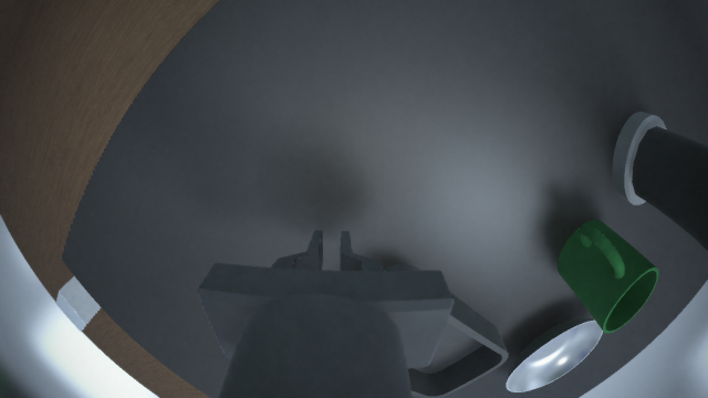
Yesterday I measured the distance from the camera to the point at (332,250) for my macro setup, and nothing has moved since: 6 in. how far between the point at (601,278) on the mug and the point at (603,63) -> Around 5 in
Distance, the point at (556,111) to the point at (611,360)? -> Around 18 in
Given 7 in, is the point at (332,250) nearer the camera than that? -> Yes
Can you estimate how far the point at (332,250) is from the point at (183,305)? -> Around 6 in
